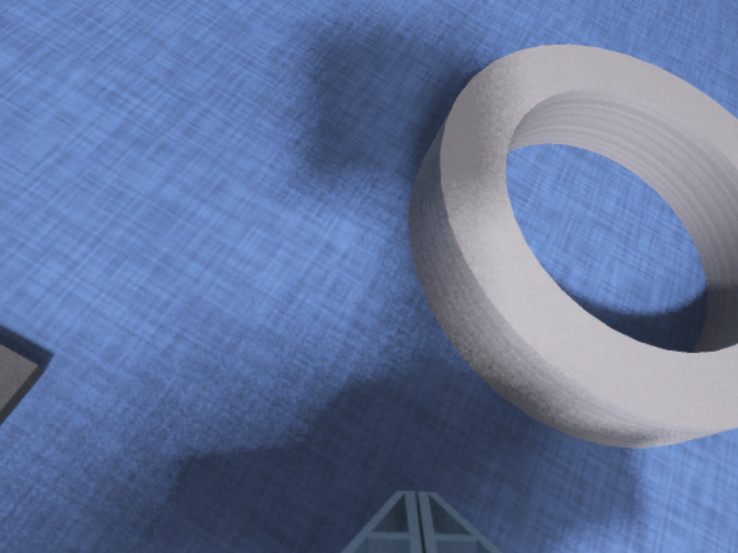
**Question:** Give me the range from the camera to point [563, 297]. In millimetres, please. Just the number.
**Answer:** 126

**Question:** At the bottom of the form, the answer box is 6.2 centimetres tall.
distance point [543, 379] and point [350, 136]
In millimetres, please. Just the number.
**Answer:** 84

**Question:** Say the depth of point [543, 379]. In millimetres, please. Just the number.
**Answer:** 123

